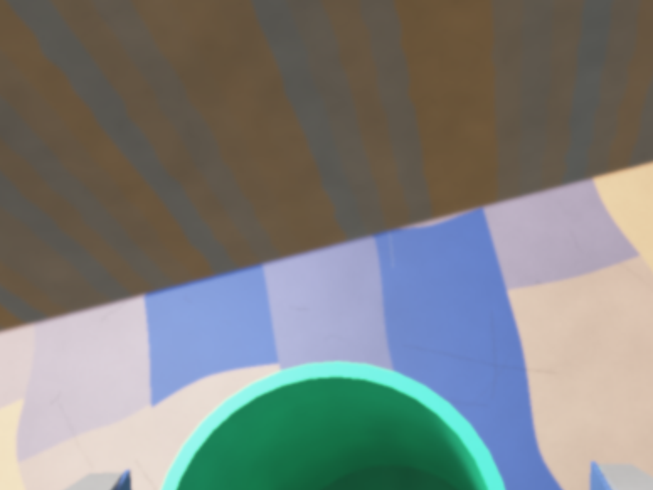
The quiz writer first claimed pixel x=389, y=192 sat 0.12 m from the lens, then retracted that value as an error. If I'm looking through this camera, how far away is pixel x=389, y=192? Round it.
About 0.82 m.
